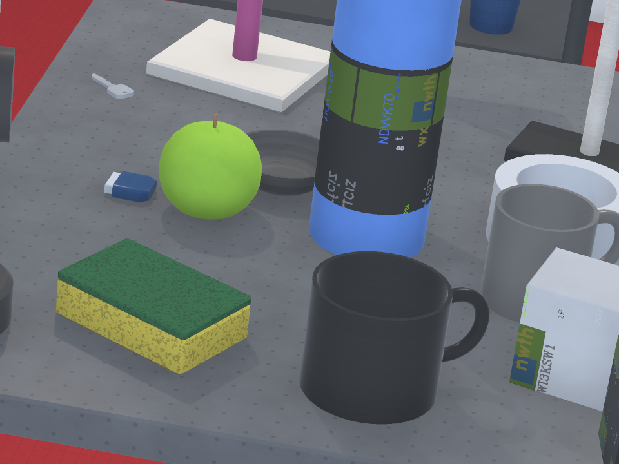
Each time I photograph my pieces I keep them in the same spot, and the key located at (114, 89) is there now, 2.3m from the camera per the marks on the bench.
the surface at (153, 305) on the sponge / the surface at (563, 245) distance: 0.4m
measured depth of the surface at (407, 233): 2m
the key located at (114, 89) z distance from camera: 2.3m
